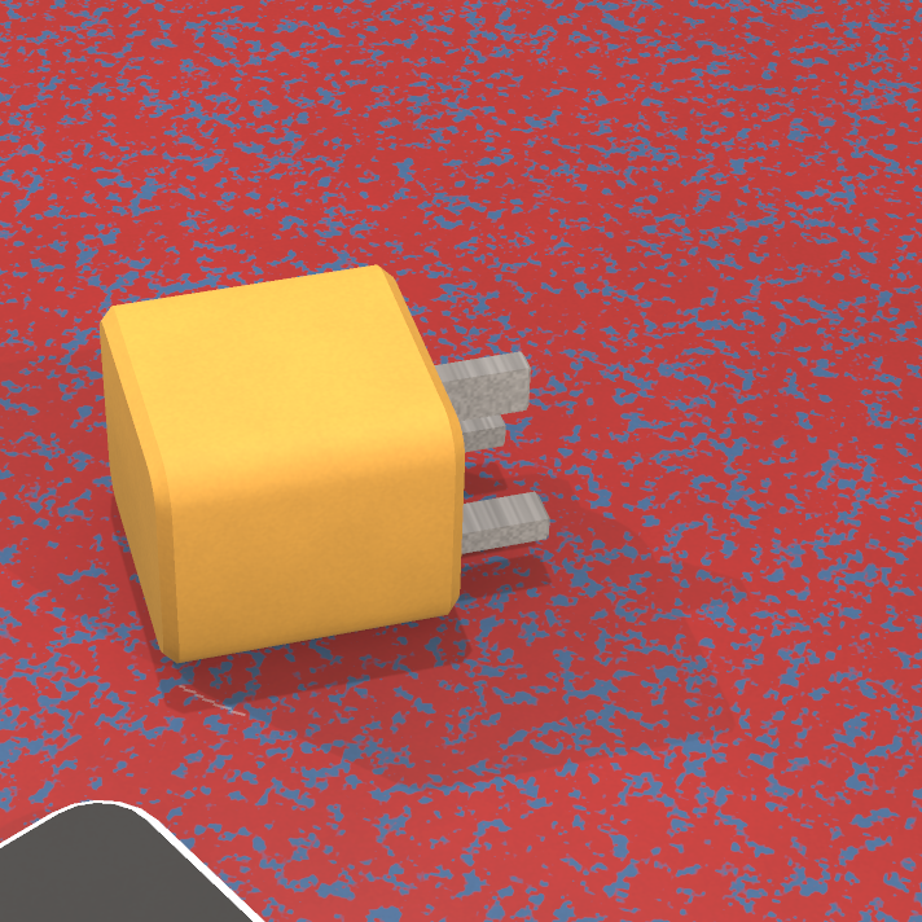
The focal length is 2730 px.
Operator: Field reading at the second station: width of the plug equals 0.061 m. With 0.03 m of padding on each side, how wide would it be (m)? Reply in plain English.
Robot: That would be 0.121 m.
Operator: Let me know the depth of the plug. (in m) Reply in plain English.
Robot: The plug has a depth from the camera of 0.375 m.
